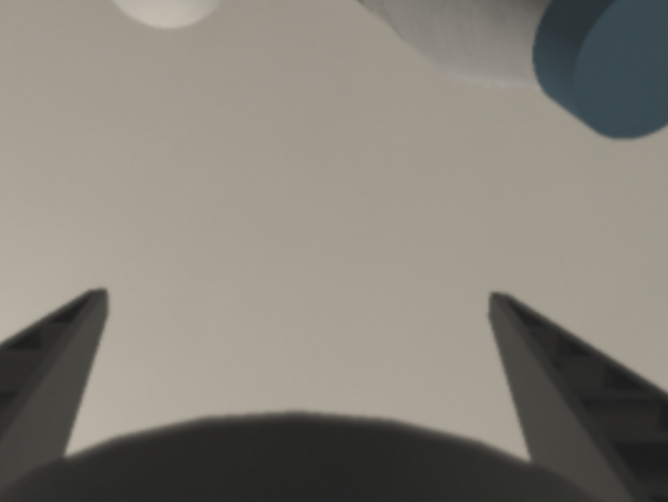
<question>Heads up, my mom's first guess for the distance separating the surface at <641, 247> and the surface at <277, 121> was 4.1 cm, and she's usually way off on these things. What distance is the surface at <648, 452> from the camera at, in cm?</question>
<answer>9.8</answer>
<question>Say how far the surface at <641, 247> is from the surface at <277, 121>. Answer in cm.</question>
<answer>19.4</answer>
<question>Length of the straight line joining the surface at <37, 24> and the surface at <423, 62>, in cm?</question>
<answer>13.7</answer>
